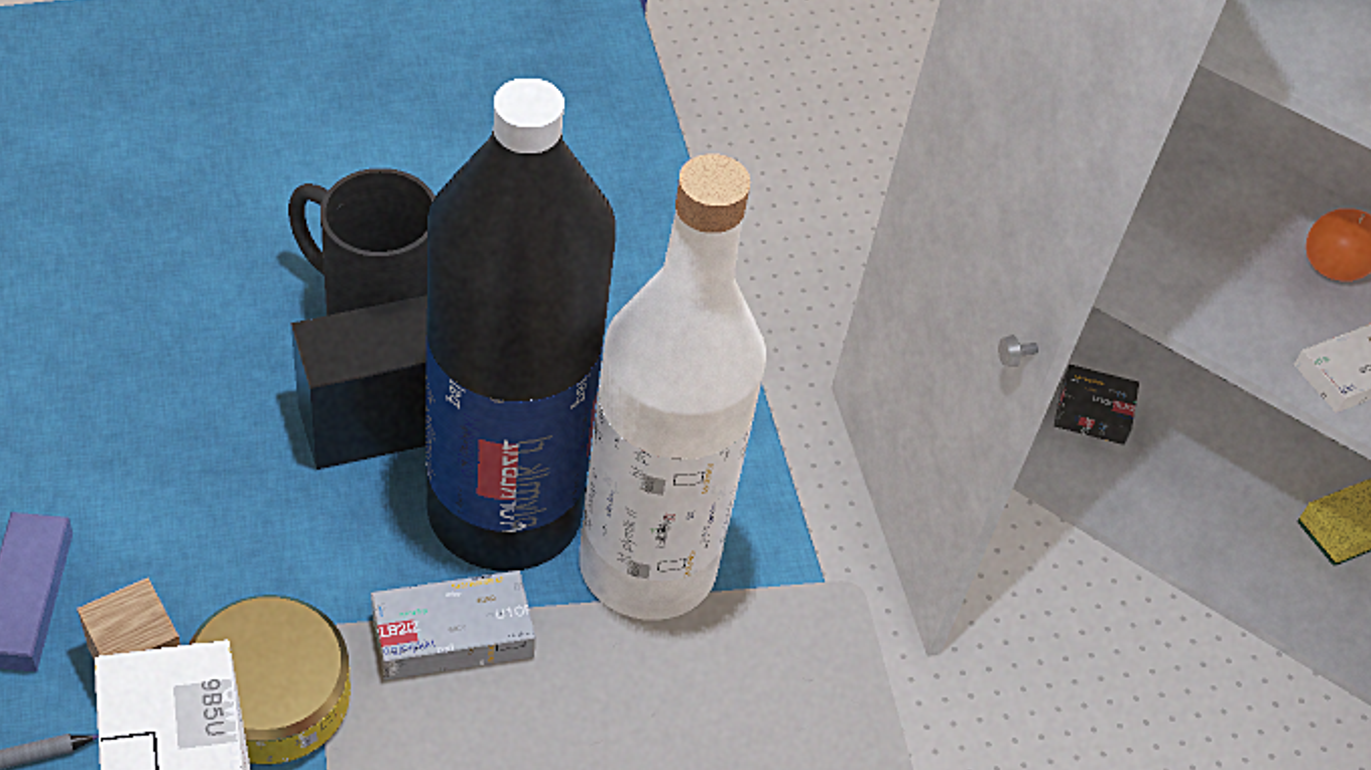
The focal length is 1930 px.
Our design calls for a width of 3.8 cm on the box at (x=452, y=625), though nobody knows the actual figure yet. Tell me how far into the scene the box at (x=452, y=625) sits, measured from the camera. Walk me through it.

Real span ≈ 4.7 cm
Endpoints: (447, 580), (460, 668)
Span in pixels = √((460 - 447)² + (668 - 580)²) = 89 px
Distance = focal length × real span / span in pixels = 1930 × 4.7 / 89 = 101.9 cm
